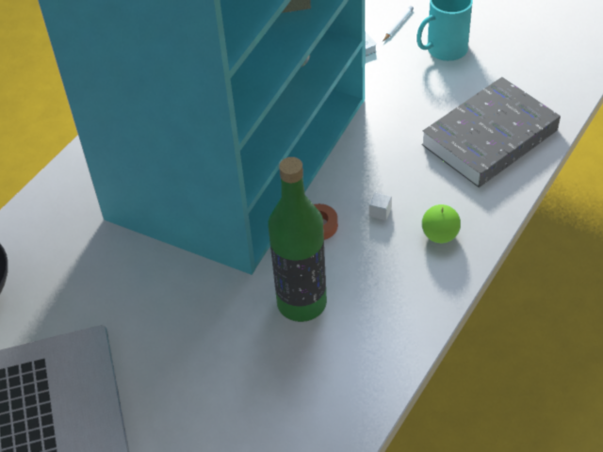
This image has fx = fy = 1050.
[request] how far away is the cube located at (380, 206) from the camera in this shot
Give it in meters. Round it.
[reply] around 1.7 m
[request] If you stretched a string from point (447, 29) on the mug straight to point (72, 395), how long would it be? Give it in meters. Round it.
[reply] around 0.9 m
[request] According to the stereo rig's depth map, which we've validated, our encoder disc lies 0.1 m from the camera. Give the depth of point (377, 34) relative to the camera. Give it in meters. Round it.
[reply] around 2 m
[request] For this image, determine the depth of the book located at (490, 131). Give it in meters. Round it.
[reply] around 1.8 m
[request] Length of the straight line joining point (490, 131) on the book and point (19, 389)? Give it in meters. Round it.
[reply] around 0.9 m
